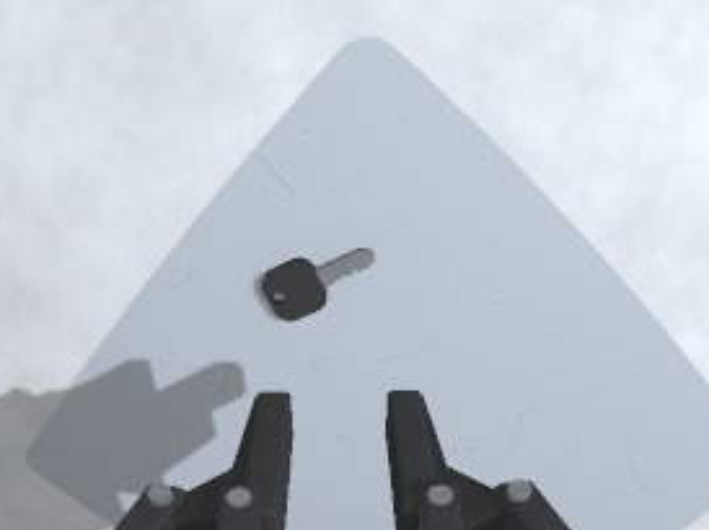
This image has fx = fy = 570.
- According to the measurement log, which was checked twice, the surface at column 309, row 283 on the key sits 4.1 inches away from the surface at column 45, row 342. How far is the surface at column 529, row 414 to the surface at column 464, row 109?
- approximately 4.5 inches
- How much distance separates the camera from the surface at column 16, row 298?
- approximately 7.2 inches
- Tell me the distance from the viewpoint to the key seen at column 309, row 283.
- approximately 6.9 inches
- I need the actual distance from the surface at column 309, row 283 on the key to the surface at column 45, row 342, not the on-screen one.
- 4.1 inches
